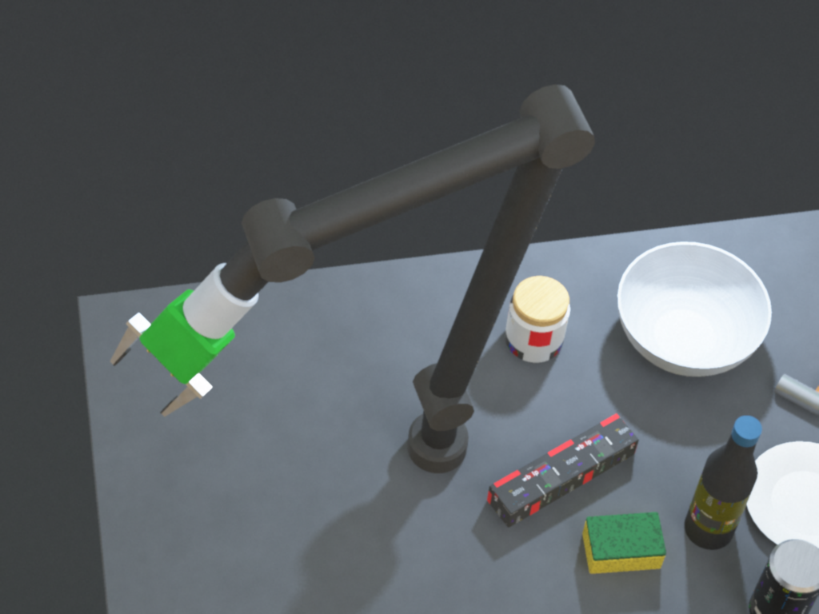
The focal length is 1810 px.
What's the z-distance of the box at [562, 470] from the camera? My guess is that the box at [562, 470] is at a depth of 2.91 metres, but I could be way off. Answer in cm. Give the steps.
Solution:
Real size: about 5.2 cm
Endpoints: (552, 451), (574, 489)
Size in the image = sqrt((574 - 552)^2 + (489 - 451)^2) = 44 px
Depth = focal length * real size / size in the image = 1810 * 5.2 / 44 = 213.9 cm
